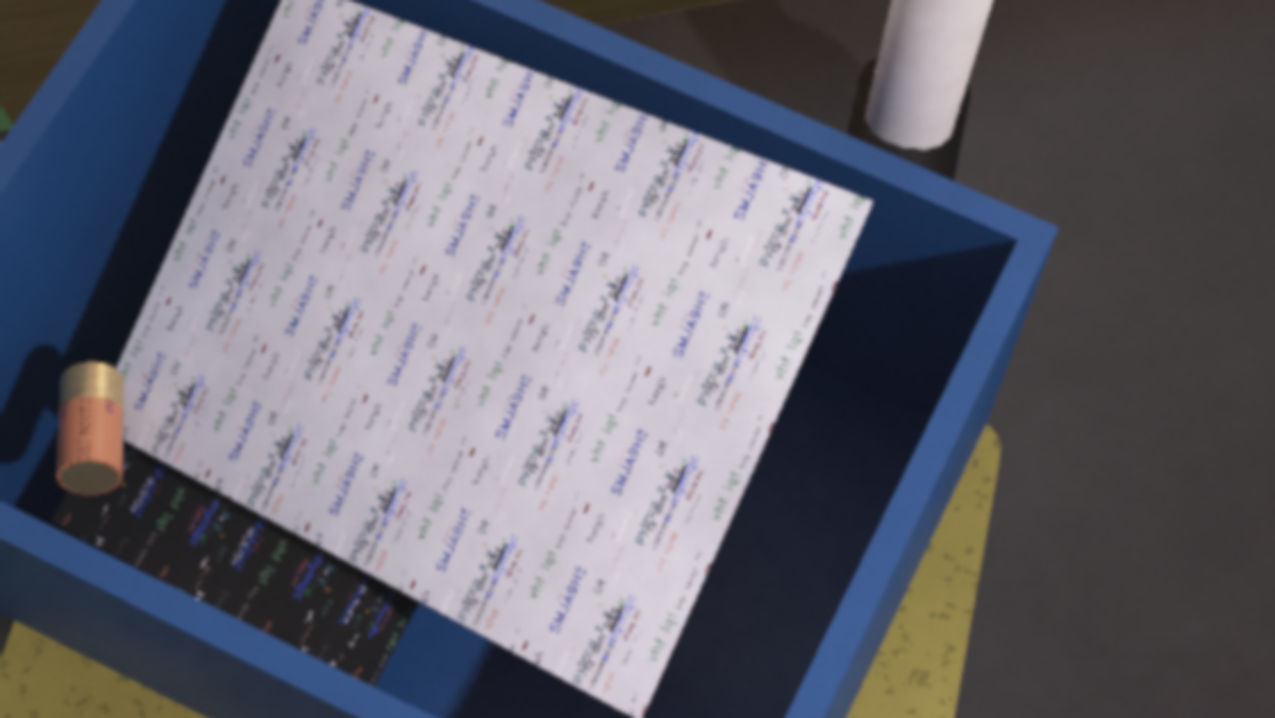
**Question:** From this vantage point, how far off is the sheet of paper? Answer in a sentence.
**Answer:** The distance from the camera to the sheet of paper is 85.3 cm.

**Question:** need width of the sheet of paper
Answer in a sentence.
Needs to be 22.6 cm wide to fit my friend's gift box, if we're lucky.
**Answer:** The width across the sheet of paper works out to 20.9 cm.

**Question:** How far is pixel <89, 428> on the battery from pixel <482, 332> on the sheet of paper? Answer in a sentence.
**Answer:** Measured in 3D, the distance from pixel <89, 428> on the battery to pixel <482, 332> on the sheet of paper is 17.3 cm.

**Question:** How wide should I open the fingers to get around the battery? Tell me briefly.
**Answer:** The battery measures 2.4 cm across.

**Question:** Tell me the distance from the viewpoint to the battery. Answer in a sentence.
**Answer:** Relative to the camera, the battery sits at a depth of 88.6 cm.

